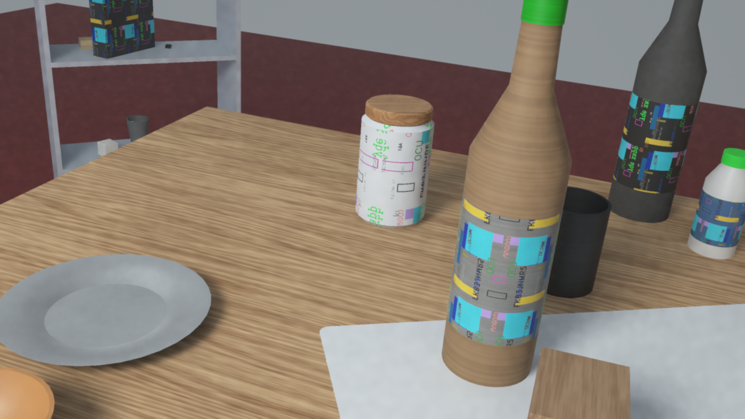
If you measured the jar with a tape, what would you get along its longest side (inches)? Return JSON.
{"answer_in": 5.9}

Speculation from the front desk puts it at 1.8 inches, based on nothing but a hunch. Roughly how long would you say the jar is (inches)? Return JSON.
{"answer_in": 5.9}

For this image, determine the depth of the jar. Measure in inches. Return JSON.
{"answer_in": 31.8}

